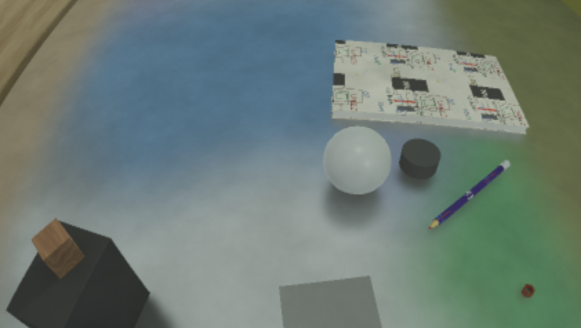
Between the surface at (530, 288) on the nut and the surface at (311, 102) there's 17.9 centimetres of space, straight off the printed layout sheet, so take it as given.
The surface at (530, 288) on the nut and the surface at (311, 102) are 17.9 centimetres apart.
